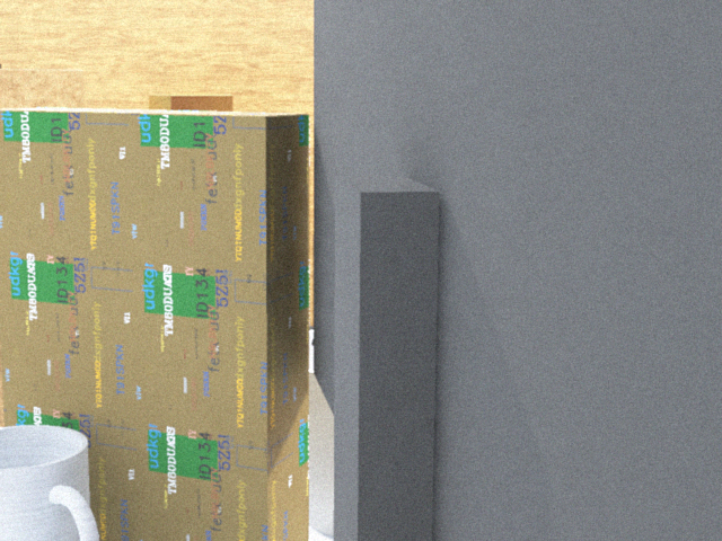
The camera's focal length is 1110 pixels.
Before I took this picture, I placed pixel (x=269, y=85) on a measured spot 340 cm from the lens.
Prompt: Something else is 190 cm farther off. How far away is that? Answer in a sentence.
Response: That comes to 530 cm.

